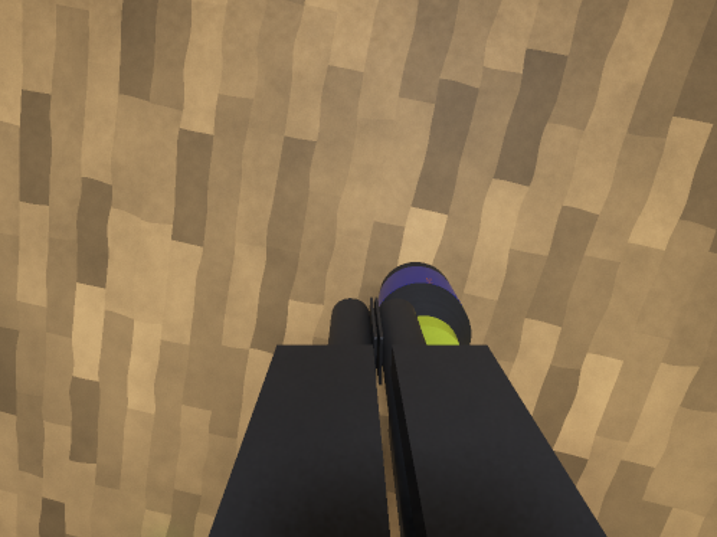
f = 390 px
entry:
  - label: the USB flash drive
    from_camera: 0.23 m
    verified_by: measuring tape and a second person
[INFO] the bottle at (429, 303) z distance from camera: 0.17 m.
